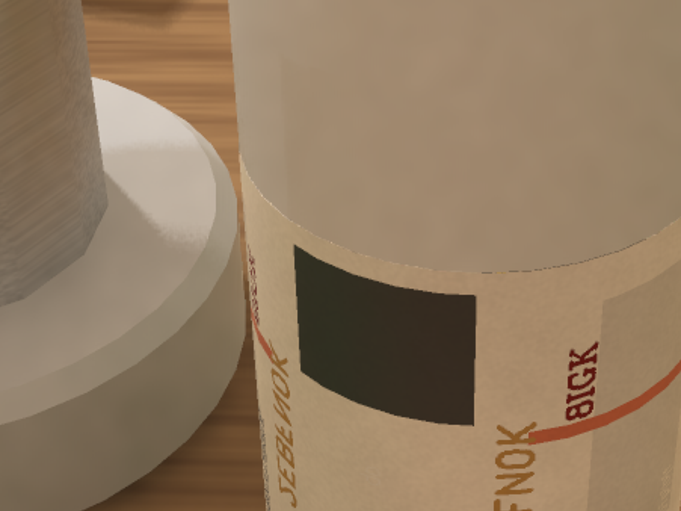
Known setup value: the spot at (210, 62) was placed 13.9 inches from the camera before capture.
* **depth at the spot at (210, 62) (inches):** 13.9
